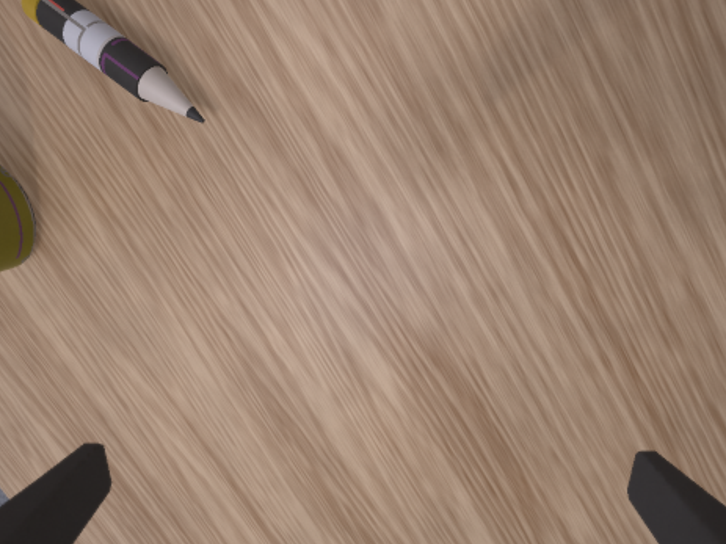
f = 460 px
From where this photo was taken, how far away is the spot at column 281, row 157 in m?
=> 0.207
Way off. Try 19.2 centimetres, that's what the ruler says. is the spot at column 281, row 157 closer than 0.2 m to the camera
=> yes
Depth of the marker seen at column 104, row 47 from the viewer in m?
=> 0.181
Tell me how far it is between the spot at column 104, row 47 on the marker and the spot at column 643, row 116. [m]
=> 0.197
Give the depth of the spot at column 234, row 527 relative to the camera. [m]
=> 0.275
